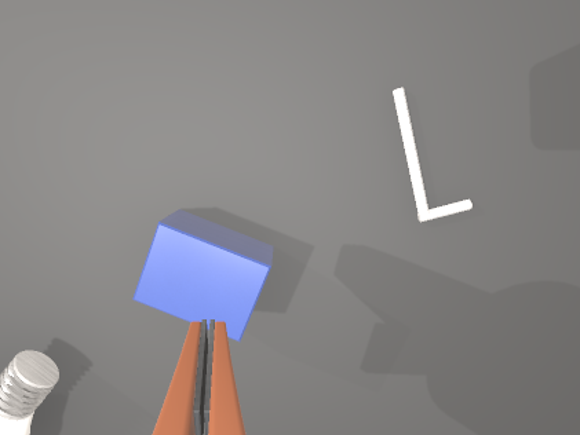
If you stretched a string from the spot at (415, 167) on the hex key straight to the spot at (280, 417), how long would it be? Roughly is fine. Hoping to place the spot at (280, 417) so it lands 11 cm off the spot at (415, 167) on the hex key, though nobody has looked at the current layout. Around 15 cm.
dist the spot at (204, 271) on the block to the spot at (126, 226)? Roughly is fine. Around 6 cm.
